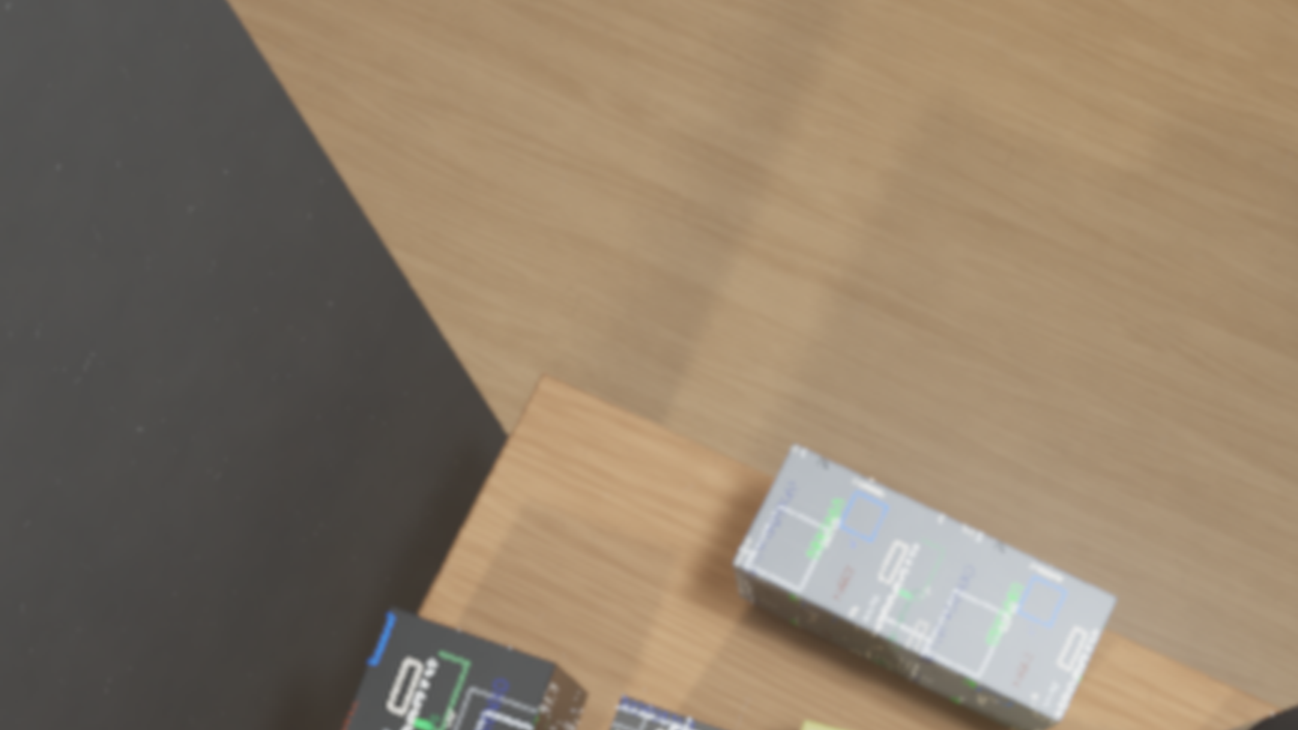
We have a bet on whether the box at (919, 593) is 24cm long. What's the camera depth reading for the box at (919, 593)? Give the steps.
True span ~ 16.6 cm
Edges: (756, 516), (1080, 670)
Apparent span = sqrt((1080 - 756)**2 + (670 - 516)**2) = 359 px
Focal length ~ 1730 px
Depth = focal length * true span / apparent span = 1730 * 16.6 / 359 = 80.0 cm
